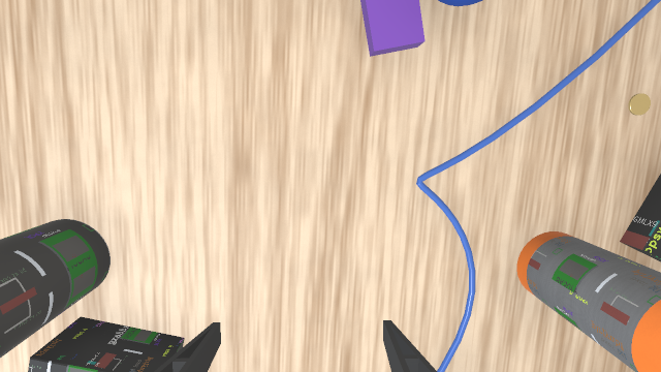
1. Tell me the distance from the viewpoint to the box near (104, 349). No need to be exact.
28 cm.
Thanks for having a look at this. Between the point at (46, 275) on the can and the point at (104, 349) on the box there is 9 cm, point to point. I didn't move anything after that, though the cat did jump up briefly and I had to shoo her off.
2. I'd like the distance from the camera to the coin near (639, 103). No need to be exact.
32 cm.
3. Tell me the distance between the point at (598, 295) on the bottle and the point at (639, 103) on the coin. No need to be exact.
19 cm.
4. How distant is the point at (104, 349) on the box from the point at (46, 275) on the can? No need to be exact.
9 cm.
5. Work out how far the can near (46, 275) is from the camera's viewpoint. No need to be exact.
24 cm.
